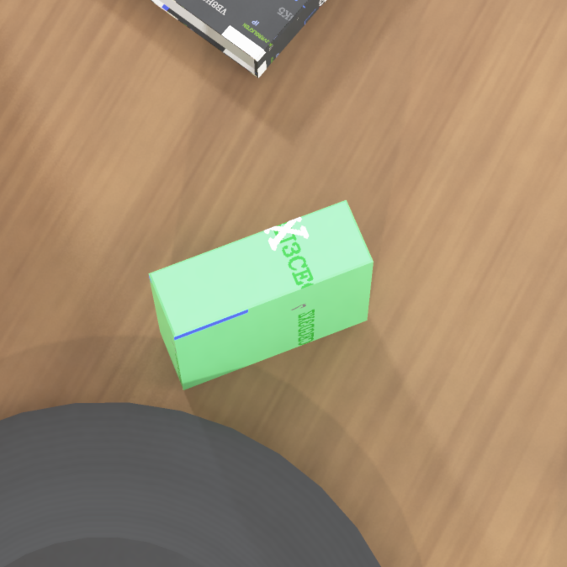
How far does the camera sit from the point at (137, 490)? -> 840 millimetres
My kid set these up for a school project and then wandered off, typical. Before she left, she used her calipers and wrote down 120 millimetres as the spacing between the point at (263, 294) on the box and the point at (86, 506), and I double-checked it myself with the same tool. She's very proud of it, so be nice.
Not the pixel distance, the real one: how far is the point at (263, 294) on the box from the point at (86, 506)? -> 120 millimetres
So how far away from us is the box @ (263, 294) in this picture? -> 793 millimetres
